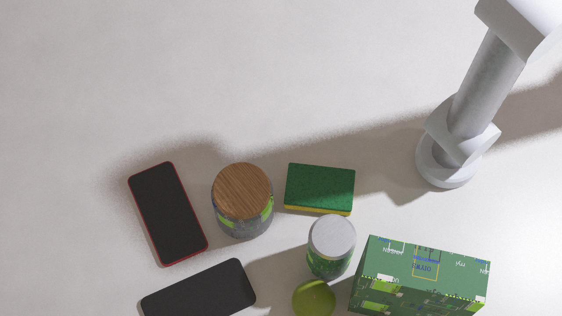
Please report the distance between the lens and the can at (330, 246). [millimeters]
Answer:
1088
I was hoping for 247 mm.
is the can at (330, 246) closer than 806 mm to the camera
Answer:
No.
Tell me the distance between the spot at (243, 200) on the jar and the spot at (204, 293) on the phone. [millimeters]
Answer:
161
